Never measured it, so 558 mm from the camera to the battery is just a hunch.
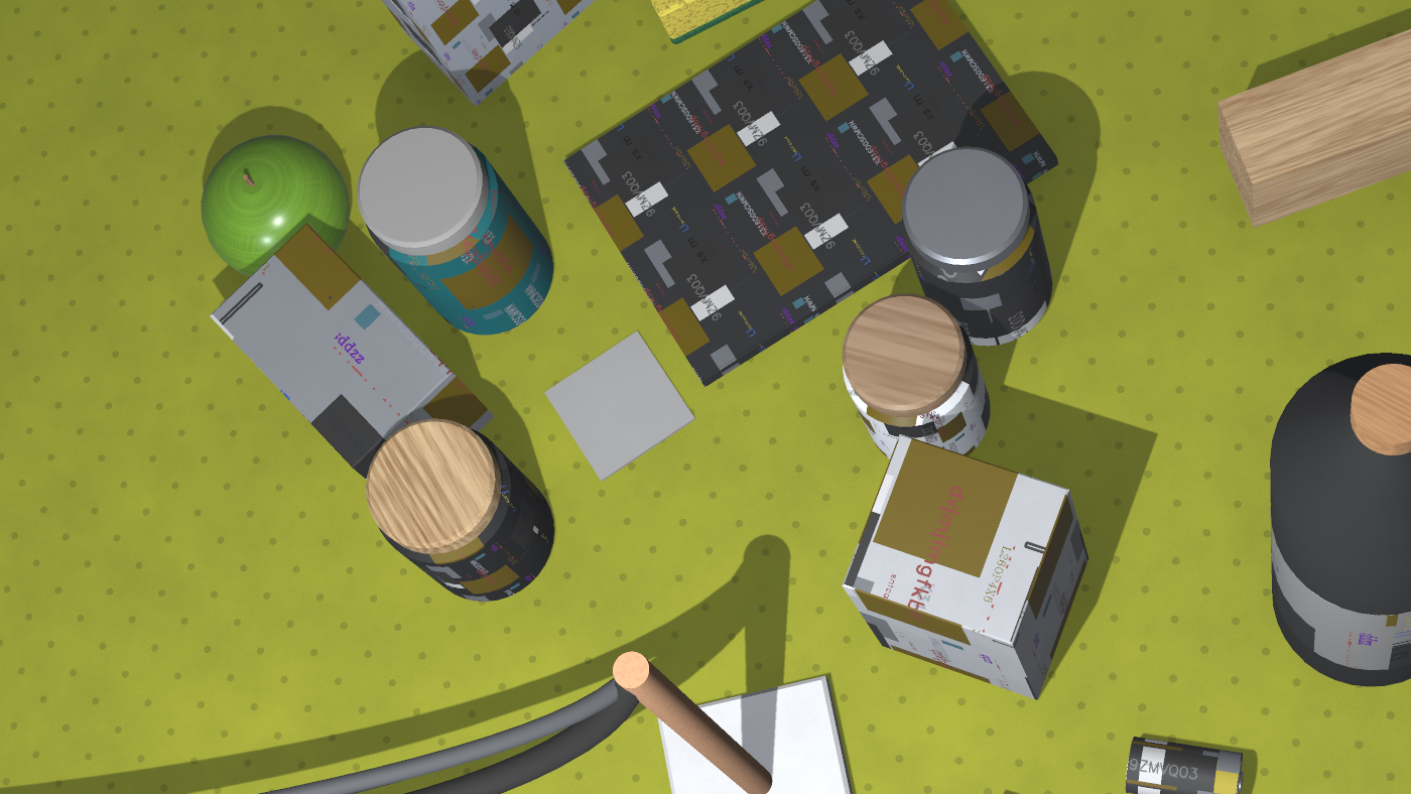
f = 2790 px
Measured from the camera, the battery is 1261 mm away.
